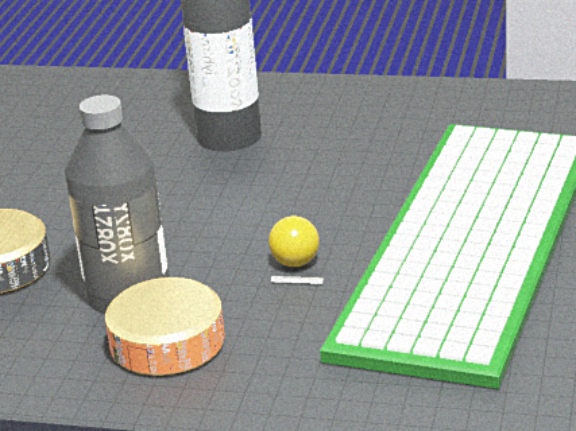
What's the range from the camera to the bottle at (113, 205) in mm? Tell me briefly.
Somewhere near 1141mm.
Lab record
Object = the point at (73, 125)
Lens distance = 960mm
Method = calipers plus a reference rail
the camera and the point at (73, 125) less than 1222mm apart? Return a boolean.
True
